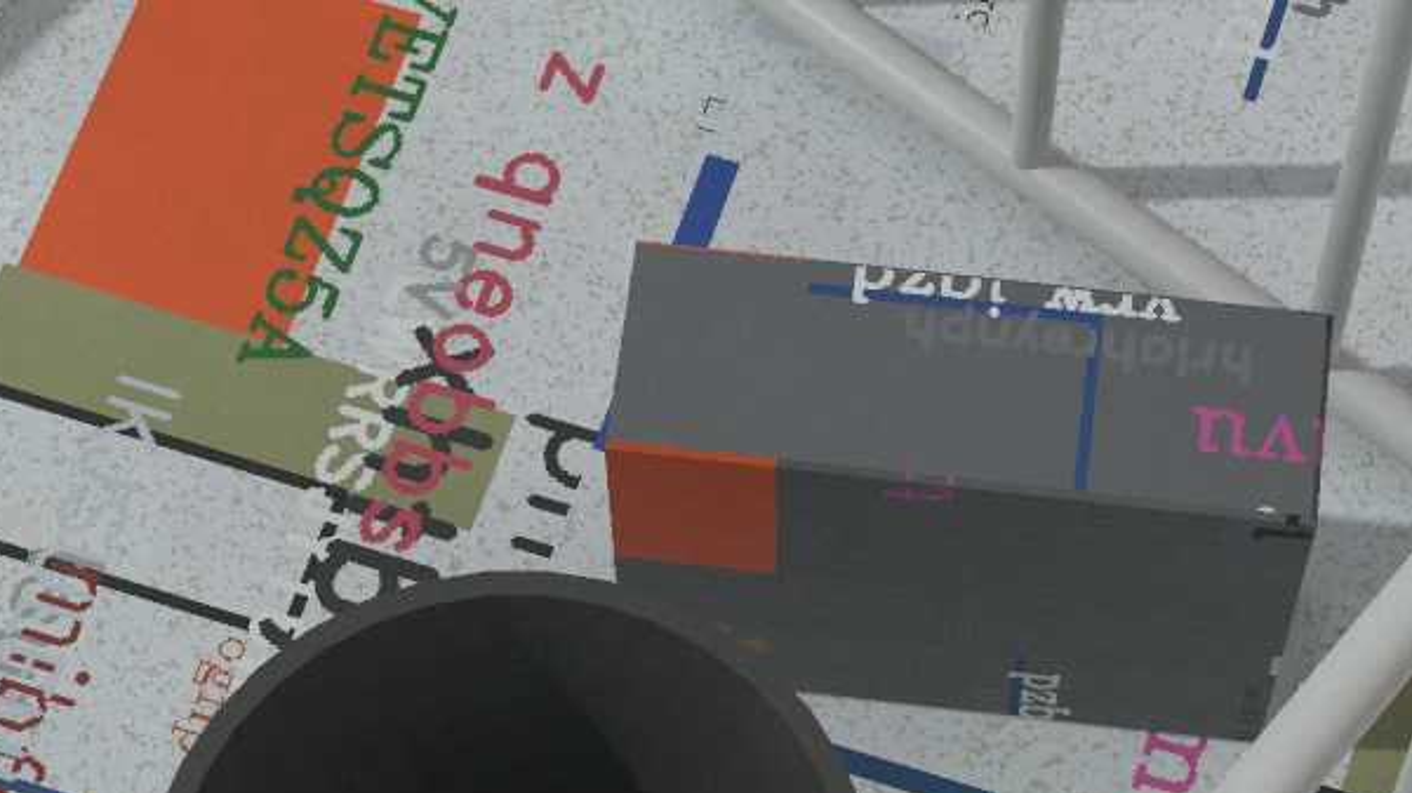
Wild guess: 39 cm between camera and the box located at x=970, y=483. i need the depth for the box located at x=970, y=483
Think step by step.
Real size ≈ 8.5 cm
Edges: (606, 455), (1313, 530)
Size in pixels = sqrt((1313 - 606)^2 + (530 - 455)^2) = 711 px
Focal length ≈ 4320 px
Distance from the camera = focal length * real size / size in pixels = 4320 * 8.5 / 711 = 51.6 cm
